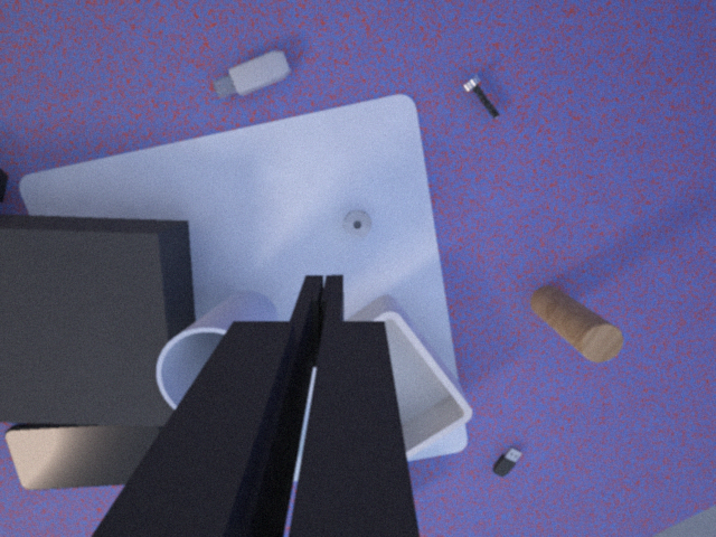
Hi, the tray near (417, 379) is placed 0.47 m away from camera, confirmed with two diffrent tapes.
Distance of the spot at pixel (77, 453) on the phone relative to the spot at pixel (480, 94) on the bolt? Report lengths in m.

about 0.588 m

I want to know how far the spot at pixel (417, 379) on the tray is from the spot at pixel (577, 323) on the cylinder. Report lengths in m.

about 0.182 m

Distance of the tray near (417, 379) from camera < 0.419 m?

nope

